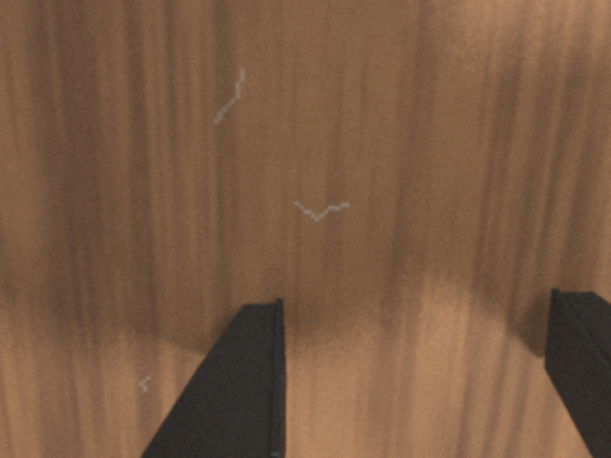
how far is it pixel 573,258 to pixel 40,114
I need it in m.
0.08
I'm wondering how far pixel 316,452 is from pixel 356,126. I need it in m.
0.06
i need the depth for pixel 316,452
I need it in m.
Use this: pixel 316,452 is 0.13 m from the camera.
0.13
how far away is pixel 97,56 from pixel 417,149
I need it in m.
0.05
